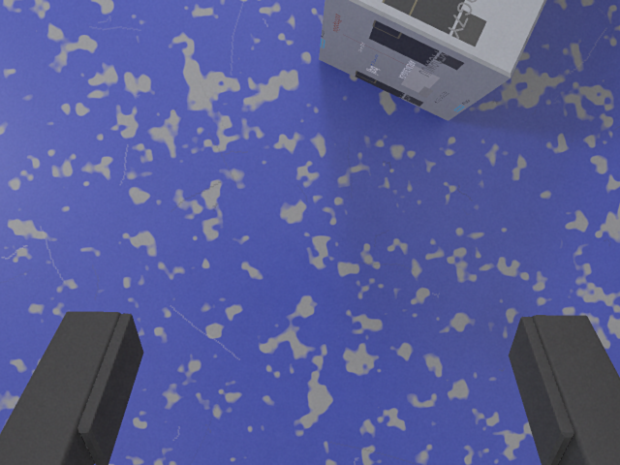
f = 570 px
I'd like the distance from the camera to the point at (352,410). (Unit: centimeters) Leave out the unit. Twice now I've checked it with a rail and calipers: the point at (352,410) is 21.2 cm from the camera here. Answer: 21.2
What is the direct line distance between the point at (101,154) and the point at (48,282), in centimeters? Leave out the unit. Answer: 5
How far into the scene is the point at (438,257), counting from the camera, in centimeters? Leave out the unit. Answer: 21.1
